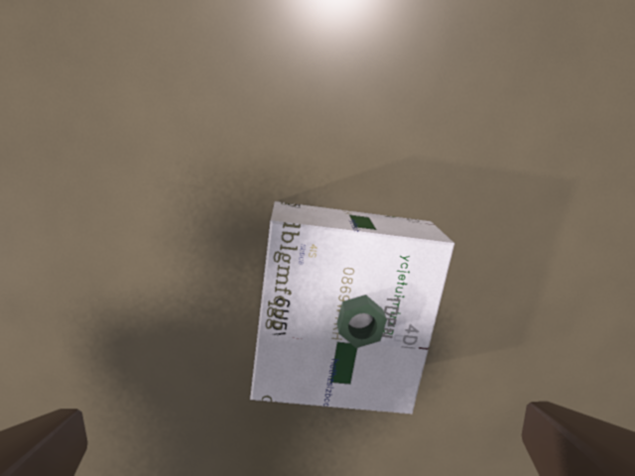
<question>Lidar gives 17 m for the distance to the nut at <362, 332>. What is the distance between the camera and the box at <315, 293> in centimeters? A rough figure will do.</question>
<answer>The depth is 16cm.</answer>
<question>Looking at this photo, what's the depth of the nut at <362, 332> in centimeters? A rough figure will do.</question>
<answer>It looks closer to 17cm, so I'd double-check that 17 m.</answer>
